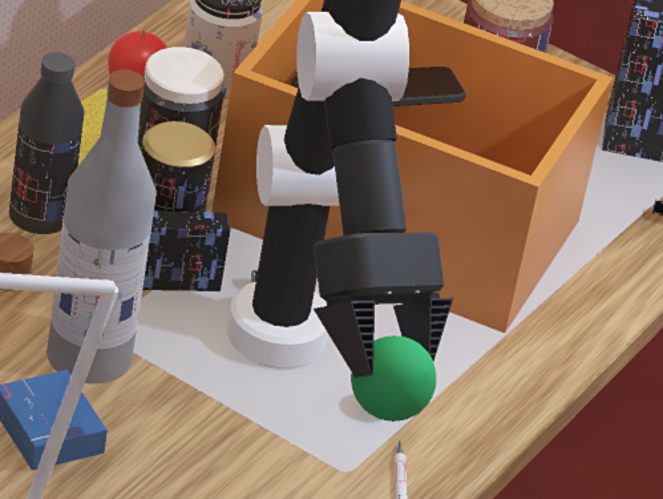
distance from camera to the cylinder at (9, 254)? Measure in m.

3.08

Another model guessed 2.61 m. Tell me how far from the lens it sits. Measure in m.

3.08

